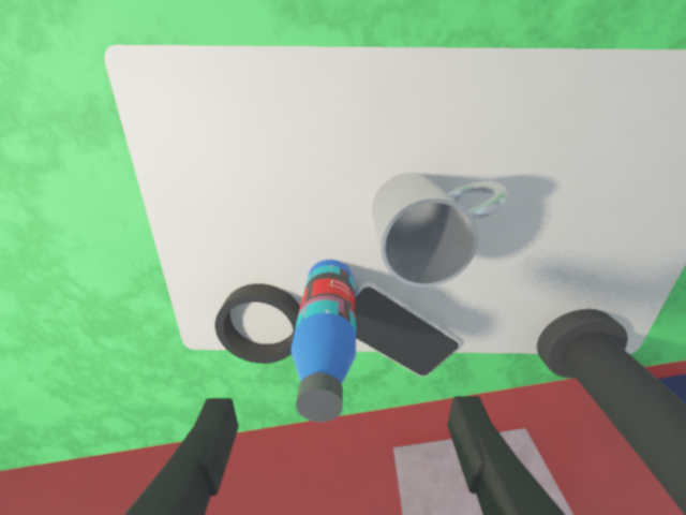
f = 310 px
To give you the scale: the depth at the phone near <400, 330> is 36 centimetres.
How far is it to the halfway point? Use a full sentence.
That would be 18 centimetres.
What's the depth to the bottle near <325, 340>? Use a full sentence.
Measured from the camera, the bottle near <325, 340> is 22.2 centimetres away.
